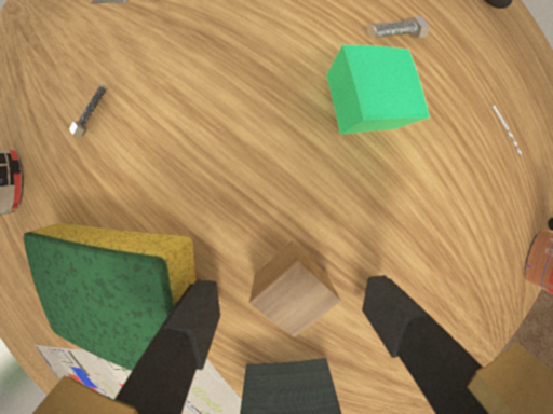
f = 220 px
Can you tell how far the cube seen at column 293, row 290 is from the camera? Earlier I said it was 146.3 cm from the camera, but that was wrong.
About 7.4 cm.
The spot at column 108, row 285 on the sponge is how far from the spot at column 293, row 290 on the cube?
About 7.2 cm.
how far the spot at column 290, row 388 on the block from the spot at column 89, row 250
About 11.4 cm.
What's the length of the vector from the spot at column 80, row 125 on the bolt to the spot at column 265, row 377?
About 17.3 cm.
